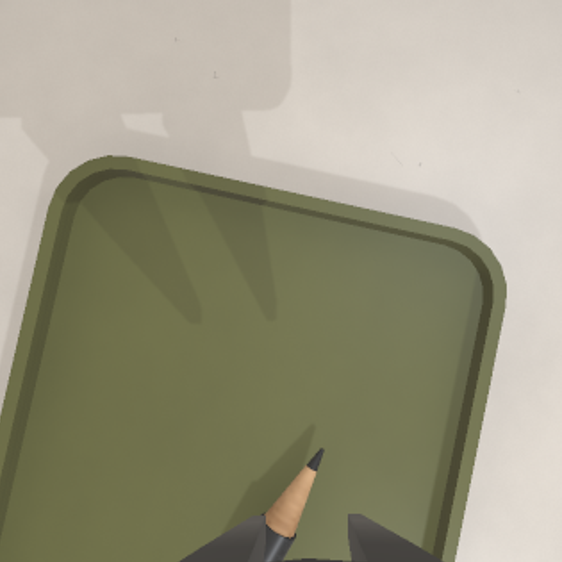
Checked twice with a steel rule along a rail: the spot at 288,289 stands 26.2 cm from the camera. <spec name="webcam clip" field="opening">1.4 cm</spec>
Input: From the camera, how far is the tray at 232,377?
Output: 25.9 cm
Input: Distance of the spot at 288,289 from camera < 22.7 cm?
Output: no
